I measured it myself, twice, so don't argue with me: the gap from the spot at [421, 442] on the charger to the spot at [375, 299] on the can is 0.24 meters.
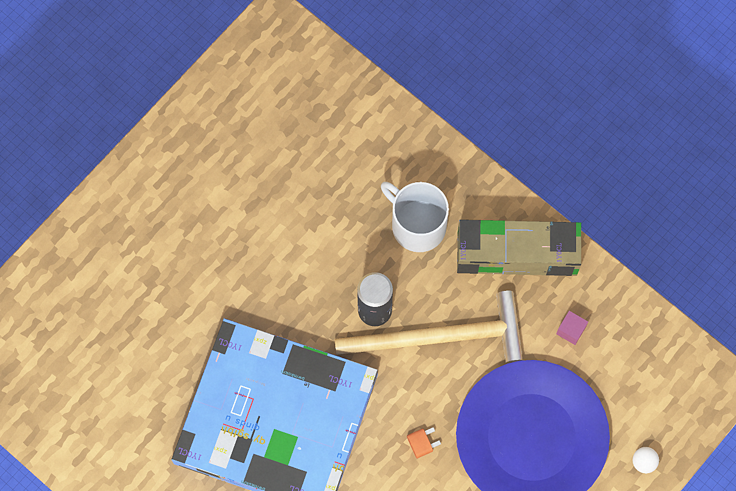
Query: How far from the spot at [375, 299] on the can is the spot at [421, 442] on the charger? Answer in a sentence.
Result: I get 0.24 meters.
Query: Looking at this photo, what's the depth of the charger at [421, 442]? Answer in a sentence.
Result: That's 3.02 meters.
